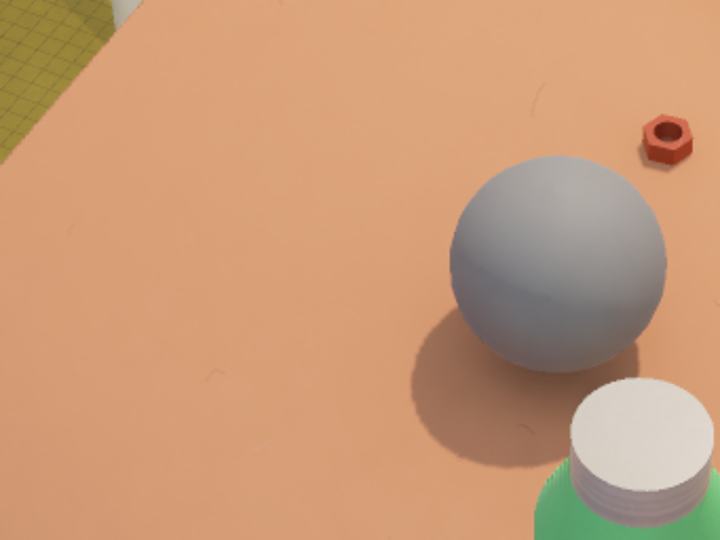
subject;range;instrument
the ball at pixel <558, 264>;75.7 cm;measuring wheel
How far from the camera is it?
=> The camera is 75.7 cm from the ball at pixel <558, 264>.
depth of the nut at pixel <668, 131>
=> The camera is 87 cm from the nut at pixel <668, 131>.
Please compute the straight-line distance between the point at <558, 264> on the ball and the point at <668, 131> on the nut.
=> I get 13.1 cm.
